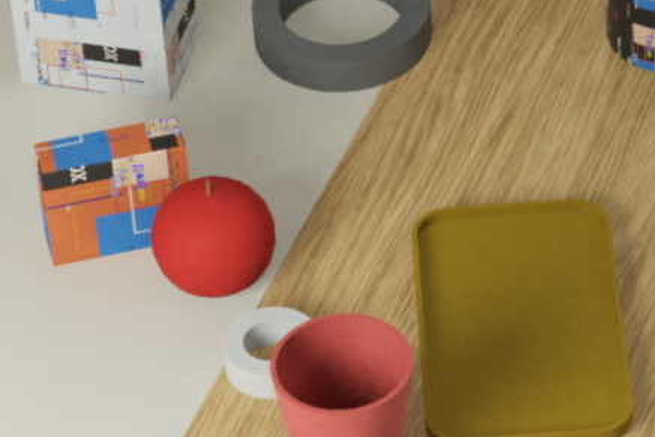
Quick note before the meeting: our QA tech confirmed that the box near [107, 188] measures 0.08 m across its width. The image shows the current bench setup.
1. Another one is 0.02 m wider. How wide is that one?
That would be 0.1 m.
